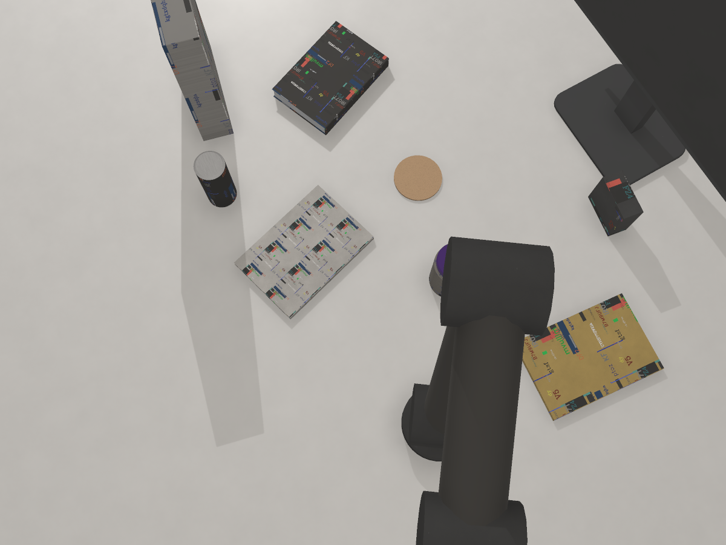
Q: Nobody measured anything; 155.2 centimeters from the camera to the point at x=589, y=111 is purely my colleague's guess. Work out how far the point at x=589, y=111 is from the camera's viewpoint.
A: approximately 144.1 centimeters
